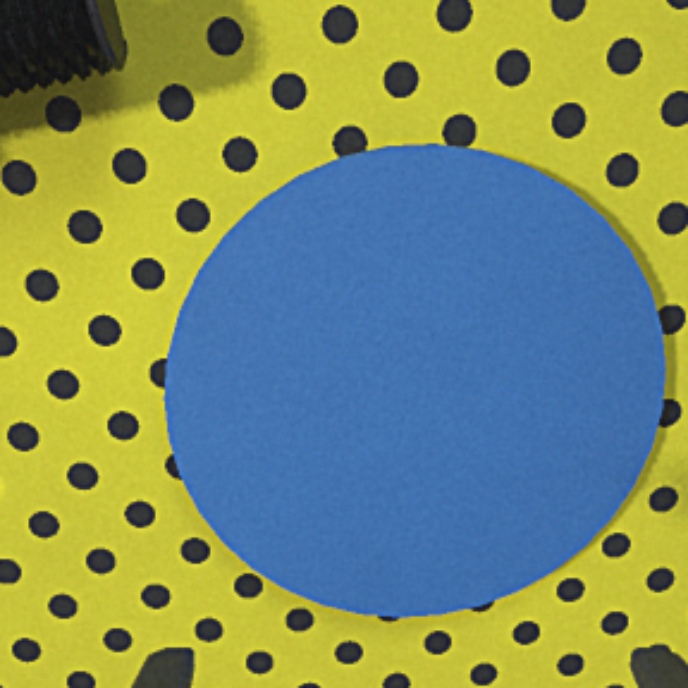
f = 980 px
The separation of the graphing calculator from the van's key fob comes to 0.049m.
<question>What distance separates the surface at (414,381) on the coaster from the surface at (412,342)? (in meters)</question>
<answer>0.008m.</answer>
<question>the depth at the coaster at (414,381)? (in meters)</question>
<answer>0.191m.</answer>
